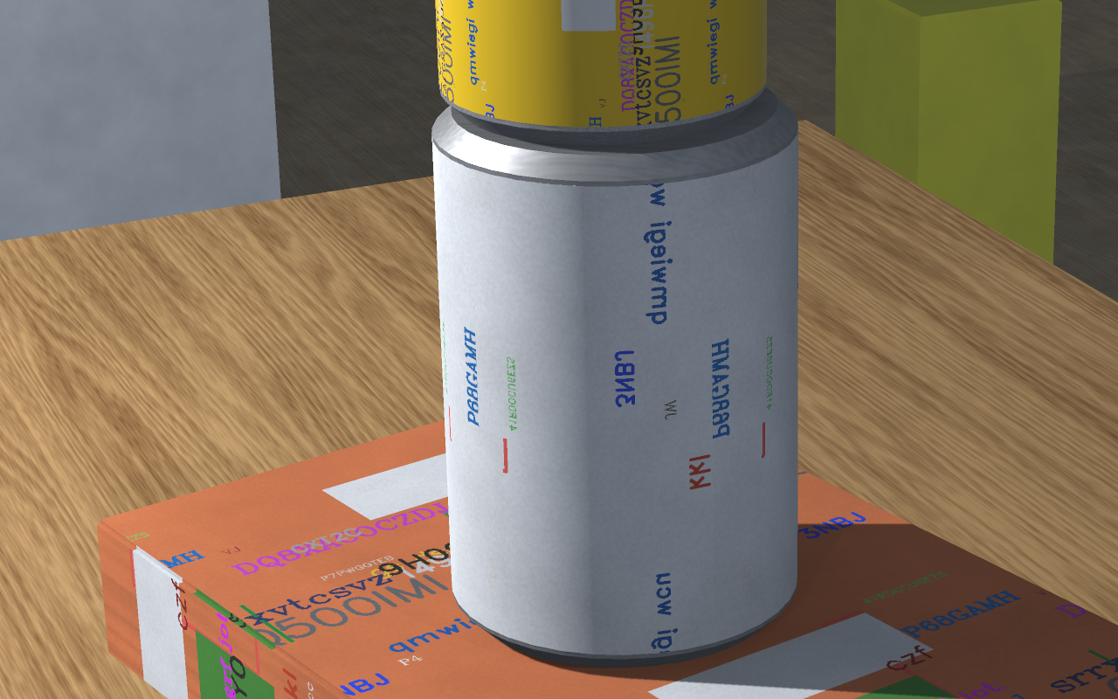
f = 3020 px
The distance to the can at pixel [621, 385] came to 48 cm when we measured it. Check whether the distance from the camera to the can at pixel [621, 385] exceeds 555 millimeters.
No
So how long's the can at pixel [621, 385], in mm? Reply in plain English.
89 millimeters end to end.
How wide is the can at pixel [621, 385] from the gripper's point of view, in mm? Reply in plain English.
59 millimeters wide.
